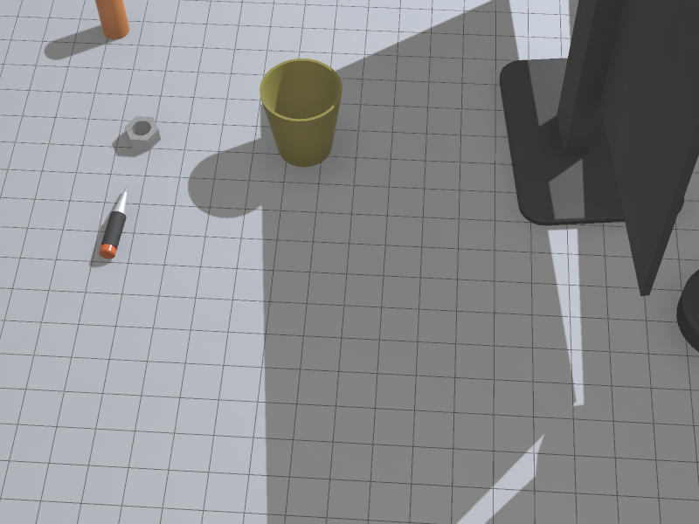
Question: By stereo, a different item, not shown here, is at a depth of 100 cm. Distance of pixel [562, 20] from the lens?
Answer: 144.2 cm

